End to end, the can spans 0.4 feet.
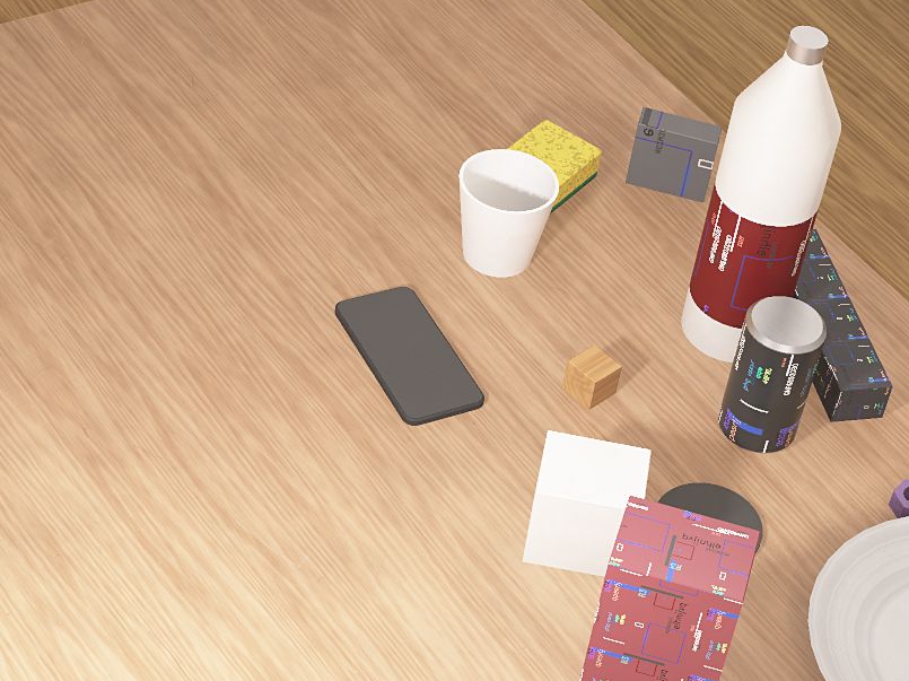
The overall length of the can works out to 0.4 feet.
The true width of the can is 0.2 feet.
